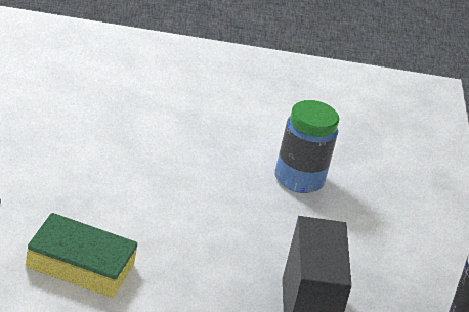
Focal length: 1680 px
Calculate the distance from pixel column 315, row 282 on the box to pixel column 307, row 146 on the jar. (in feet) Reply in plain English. Just about 0.9 ft.
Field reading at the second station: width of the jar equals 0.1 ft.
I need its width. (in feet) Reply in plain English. 0.1 ft
